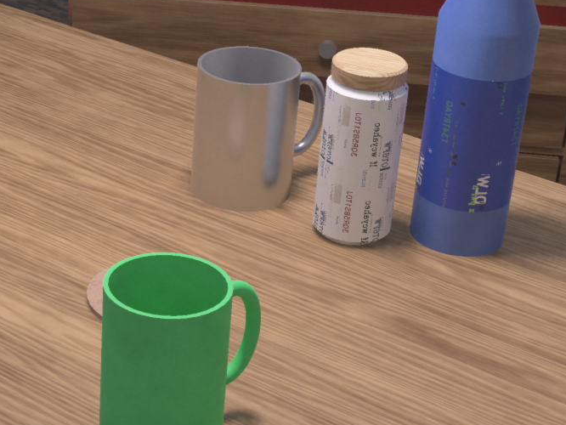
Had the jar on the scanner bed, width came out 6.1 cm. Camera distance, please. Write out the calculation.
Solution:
True size ≈ 6.1 cm (from the question)
Endpoints: (321, 141), (399, 151)
Size in the image = √((399 − 321)² + (151 − 141)²) = 79 px
Focal length ≈ 1430 px
Distance from the camera = focal length × true size / size in the image = 1430 × 6.1 / 79 = 110.4 cm
